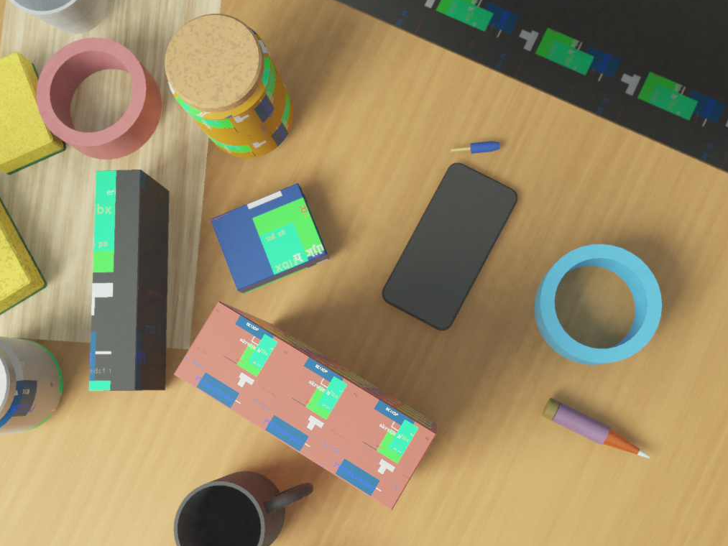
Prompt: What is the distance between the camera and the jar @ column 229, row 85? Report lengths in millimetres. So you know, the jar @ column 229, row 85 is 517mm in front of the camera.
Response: 517mm

